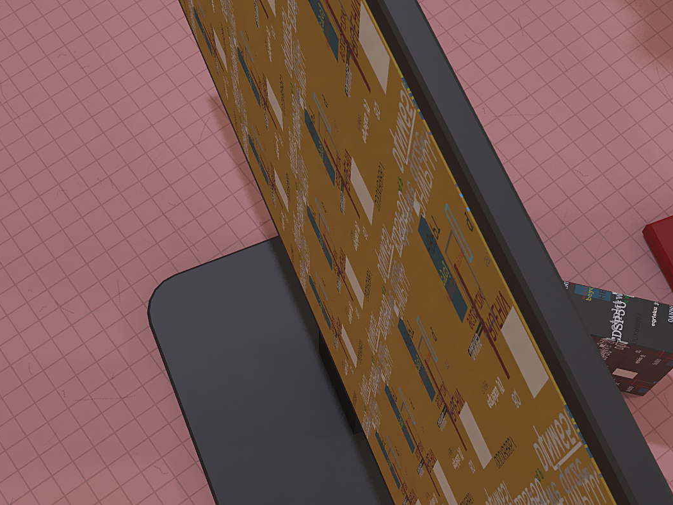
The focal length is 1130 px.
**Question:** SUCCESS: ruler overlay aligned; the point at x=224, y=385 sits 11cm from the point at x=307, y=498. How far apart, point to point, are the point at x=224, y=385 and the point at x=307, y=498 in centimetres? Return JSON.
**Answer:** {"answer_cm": 11}

